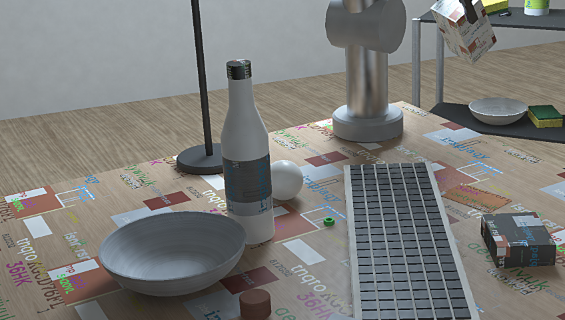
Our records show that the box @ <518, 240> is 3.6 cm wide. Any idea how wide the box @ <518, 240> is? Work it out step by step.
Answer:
Real size ≈ 3.6 cm (as stated)
So the width is 3.6 cm.
